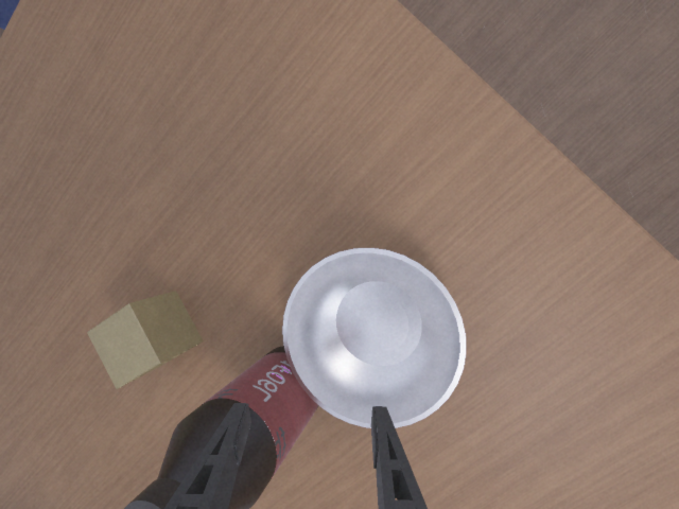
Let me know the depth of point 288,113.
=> Point 288,113 is at a depth of 260 millimeters.
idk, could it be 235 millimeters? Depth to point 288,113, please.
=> Seen from the camera, point 288,113 lies at a depth of 260 millimeters.
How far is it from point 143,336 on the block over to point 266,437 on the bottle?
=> Between point 143,336 on the block and point 266,437 on the bottle, the distance is 129 millimeters.
